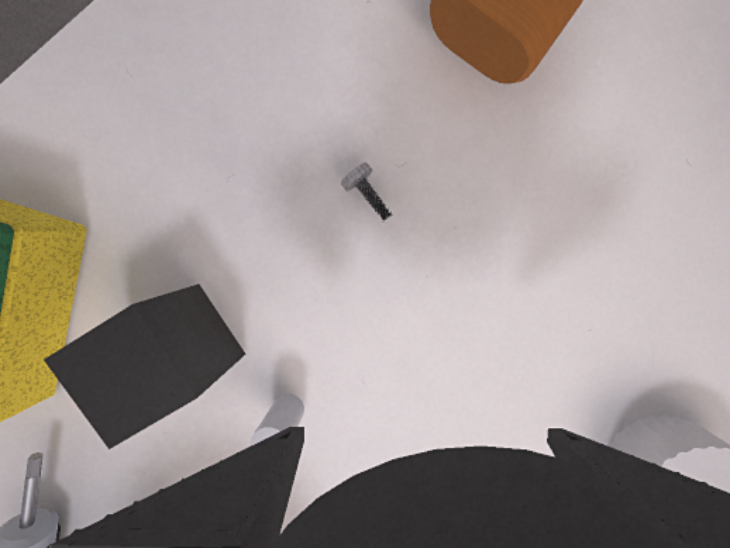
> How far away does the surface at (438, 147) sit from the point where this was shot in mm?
139
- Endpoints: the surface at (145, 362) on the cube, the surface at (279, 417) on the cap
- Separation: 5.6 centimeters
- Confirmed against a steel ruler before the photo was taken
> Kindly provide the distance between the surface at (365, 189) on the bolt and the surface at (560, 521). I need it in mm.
120
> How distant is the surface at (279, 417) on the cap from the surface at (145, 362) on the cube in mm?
56
